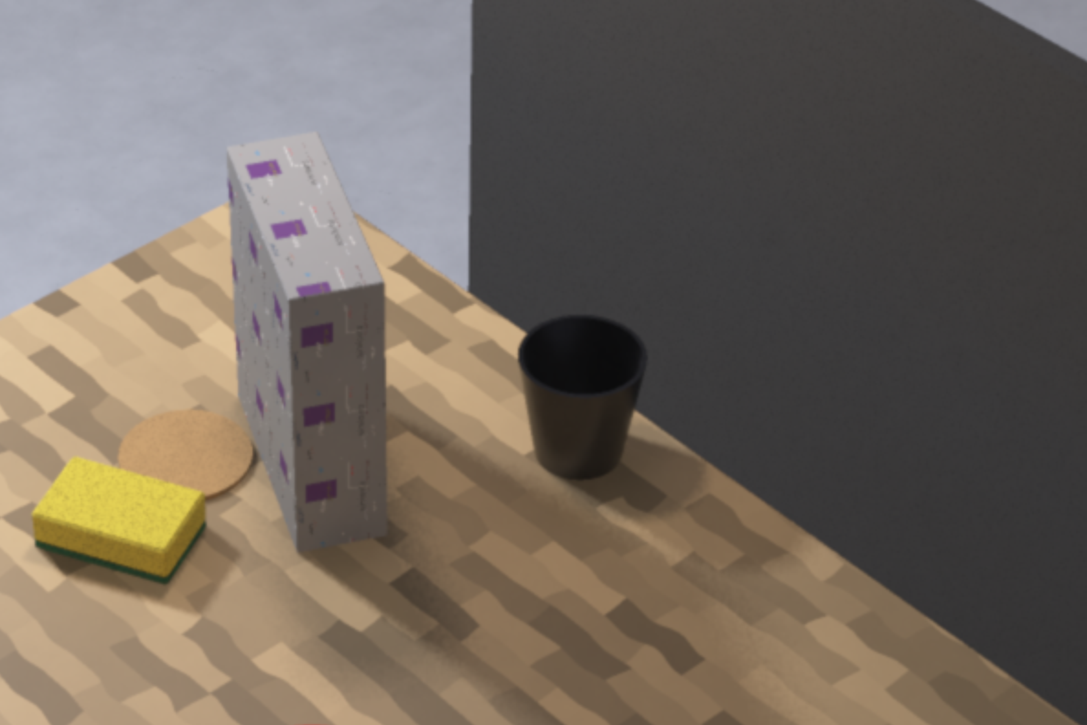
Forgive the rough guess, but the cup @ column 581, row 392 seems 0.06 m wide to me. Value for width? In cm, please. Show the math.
Distance ~ 204.0 cm
Edge pixels: (526, 397), (637, 397)
Span in pixels = 637 - 526 = 111 px
Focal length ~ 3300 px
Actual span = distance * span in pixels / focal length = 204.0 * 111 / 3300 = 6.9 cm
